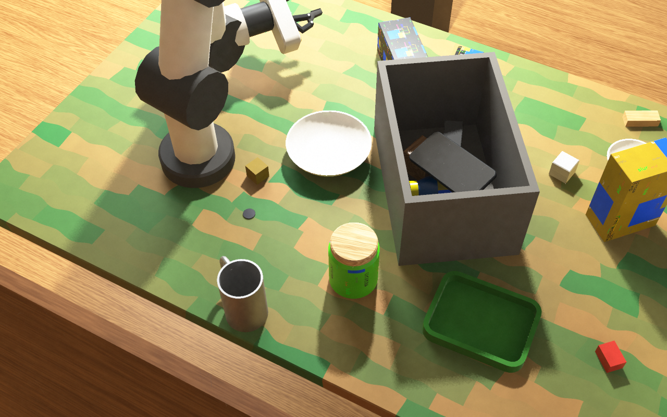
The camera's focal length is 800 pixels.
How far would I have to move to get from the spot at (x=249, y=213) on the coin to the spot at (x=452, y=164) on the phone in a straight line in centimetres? 35.2 centimeters.
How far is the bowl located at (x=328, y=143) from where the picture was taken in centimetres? 144.7 centimeters.
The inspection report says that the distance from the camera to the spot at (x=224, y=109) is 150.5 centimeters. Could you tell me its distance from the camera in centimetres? 150.5 centimeters.
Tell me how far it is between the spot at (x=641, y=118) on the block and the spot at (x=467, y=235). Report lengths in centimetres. 46.5 centimeters.
